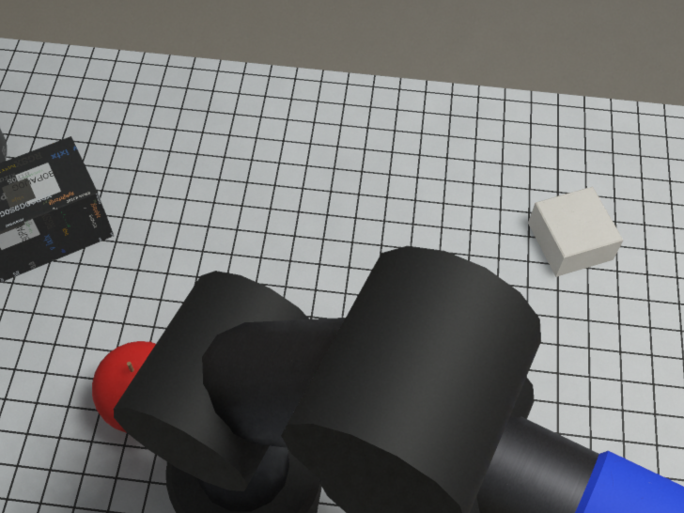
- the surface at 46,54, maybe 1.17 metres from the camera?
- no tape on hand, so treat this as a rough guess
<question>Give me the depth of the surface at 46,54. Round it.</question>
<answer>0.79 metres</answer>
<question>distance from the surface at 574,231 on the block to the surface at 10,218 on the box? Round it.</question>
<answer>0.4 metres</answer>
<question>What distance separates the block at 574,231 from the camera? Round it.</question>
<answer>0.67 metres</answer>
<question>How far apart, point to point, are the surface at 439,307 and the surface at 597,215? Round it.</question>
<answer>0.38 metres</answer>
